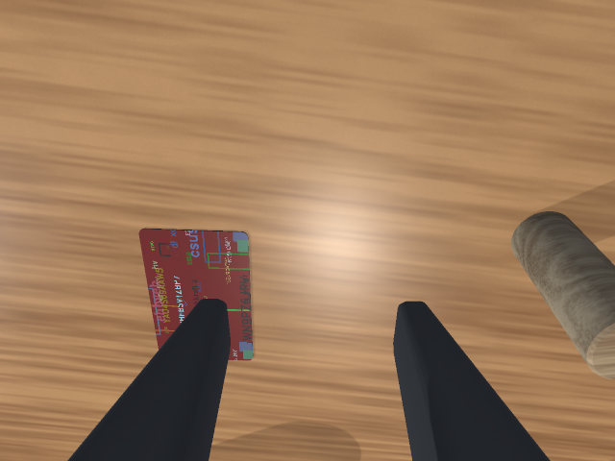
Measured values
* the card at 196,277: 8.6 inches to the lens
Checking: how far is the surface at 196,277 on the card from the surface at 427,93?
5 inches
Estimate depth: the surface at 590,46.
6.6 inches
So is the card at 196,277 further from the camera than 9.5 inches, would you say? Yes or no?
no
